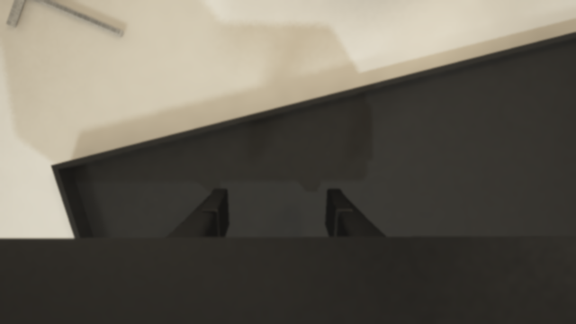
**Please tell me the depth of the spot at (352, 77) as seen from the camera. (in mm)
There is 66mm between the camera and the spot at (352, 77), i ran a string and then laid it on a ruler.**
66mm

